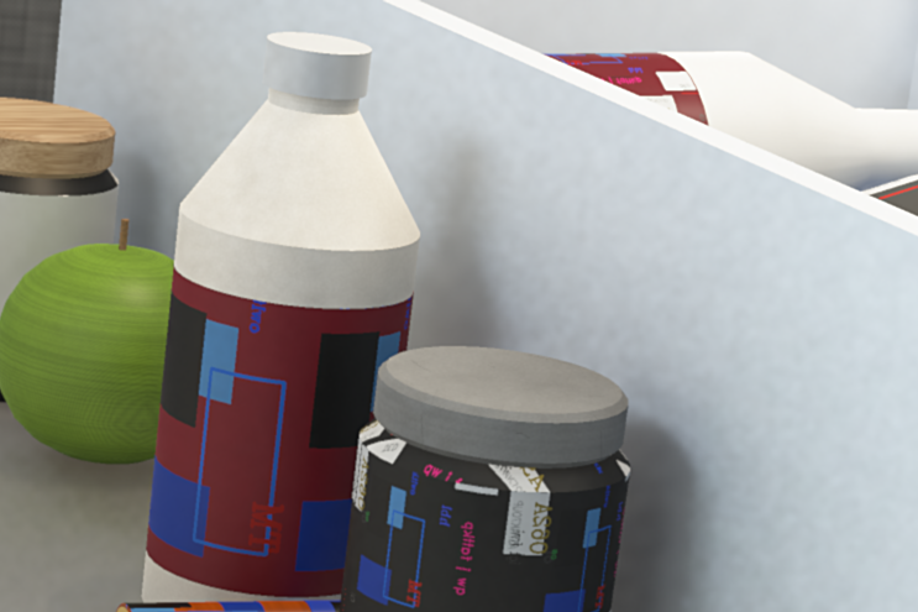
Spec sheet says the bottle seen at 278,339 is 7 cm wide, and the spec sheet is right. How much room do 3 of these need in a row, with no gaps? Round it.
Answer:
21 cm.
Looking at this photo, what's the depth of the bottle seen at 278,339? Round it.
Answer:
Roughly 102 cm.
